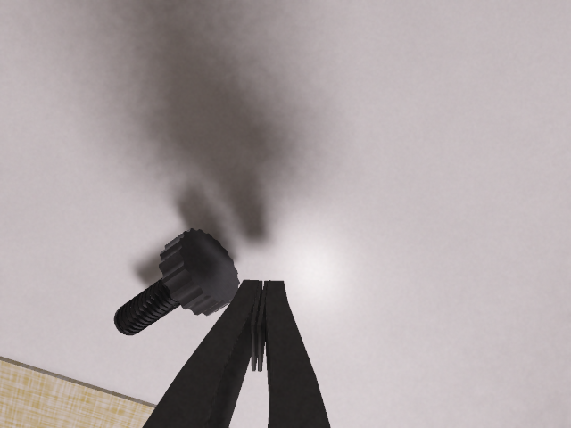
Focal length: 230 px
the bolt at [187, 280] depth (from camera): 0.108 m.
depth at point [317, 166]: 0.14 m.
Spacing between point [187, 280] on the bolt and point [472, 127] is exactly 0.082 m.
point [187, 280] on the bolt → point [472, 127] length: 0.082 m.
